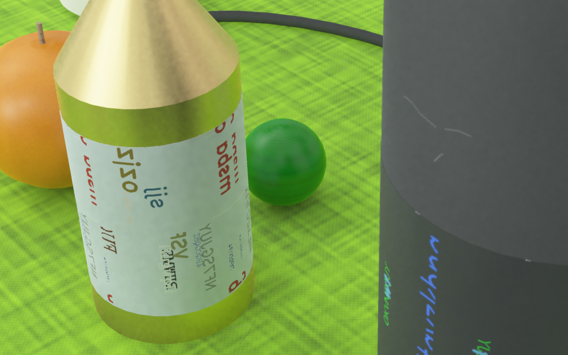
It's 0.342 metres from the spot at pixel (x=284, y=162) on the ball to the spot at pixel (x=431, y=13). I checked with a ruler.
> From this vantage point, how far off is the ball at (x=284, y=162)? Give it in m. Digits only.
0.627
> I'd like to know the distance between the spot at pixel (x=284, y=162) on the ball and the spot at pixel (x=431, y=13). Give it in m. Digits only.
0.342
